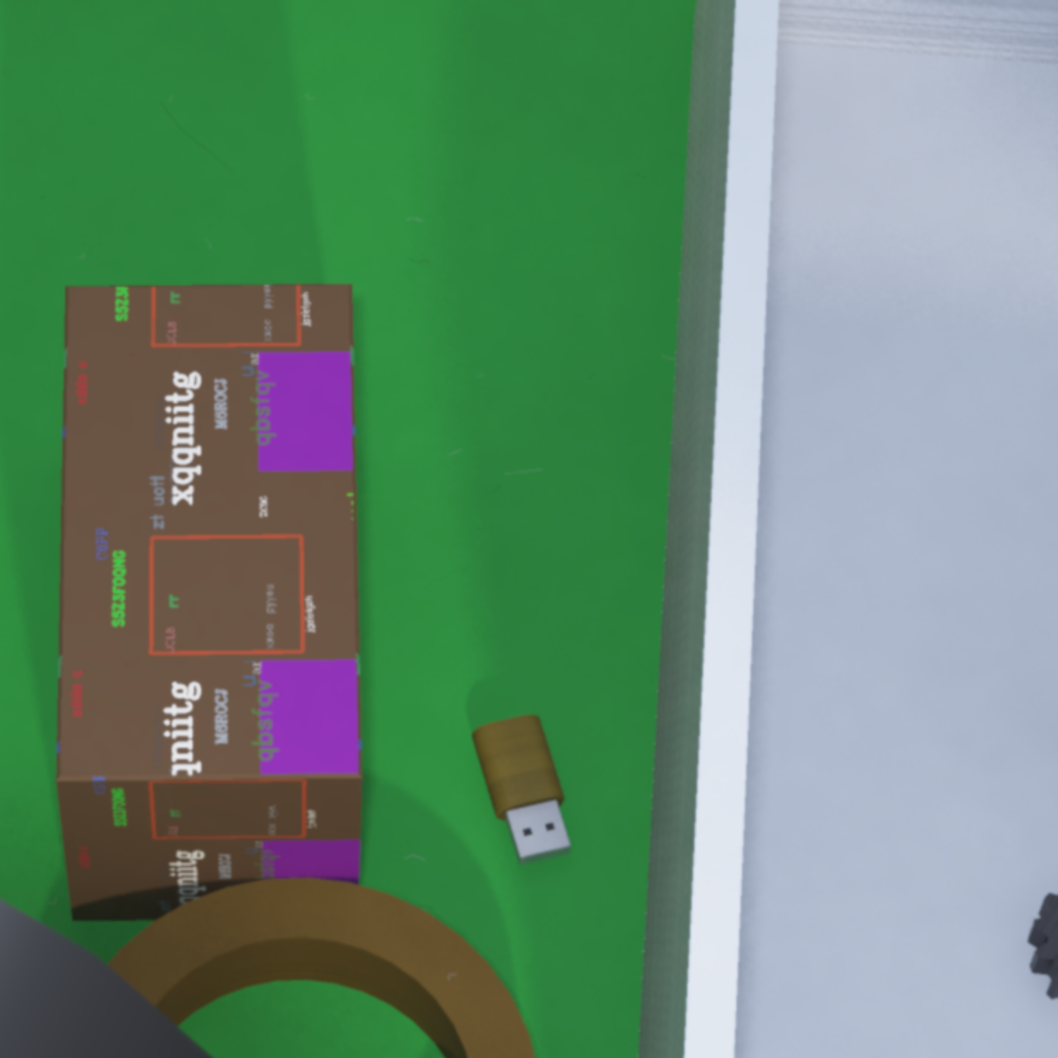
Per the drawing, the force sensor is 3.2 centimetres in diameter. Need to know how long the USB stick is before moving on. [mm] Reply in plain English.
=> It's 34 millimetres long.
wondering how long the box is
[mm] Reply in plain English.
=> It's 135 millimetres long.
